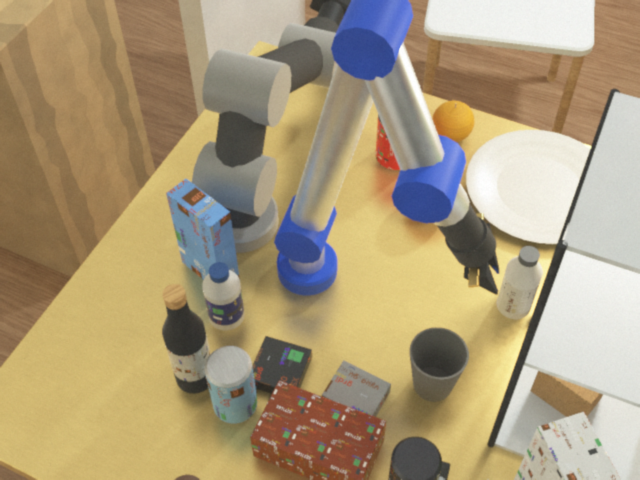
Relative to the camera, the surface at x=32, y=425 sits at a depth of 1287 millimetres.
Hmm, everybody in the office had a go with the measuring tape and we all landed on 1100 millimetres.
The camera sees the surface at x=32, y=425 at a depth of 1100 millimetres.
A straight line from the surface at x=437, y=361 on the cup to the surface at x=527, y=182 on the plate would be 359 millimetres long.
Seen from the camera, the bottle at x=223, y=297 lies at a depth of 1121 millimetres.
